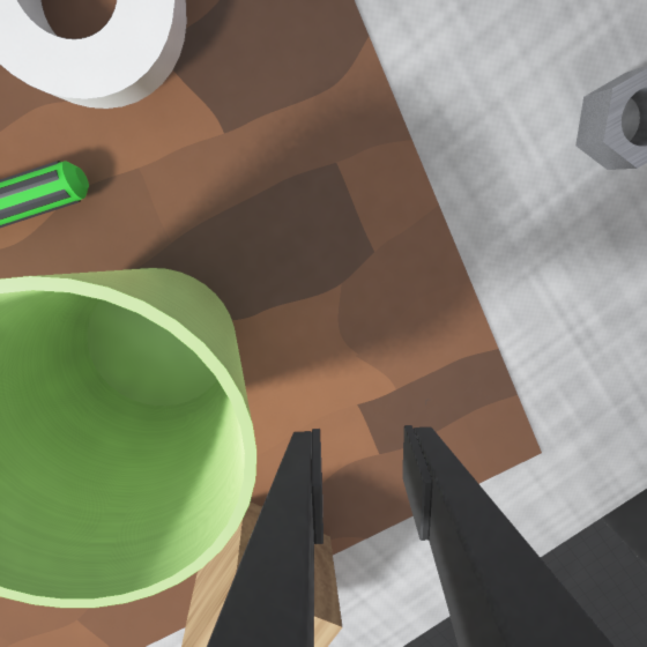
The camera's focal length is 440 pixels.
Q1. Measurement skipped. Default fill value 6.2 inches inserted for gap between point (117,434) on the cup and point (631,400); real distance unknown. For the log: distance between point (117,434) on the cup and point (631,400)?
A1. 9.5 inches

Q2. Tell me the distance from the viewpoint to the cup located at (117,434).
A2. 6.9 inches

